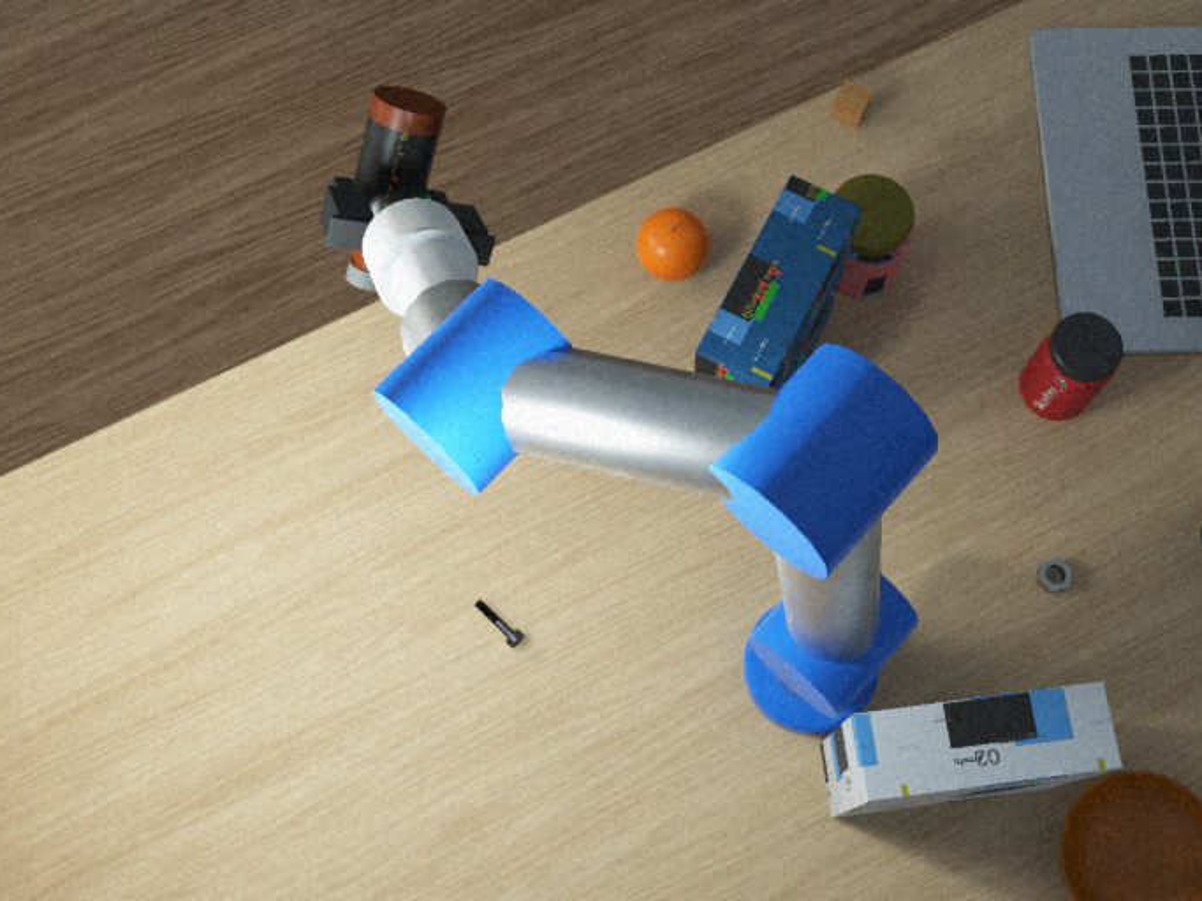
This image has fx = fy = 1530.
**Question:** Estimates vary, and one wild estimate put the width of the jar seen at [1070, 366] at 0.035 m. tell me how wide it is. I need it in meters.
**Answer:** About 0.059 m across.

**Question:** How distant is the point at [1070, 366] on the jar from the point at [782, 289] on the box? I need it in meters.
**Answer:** It comes to 0.265 m.

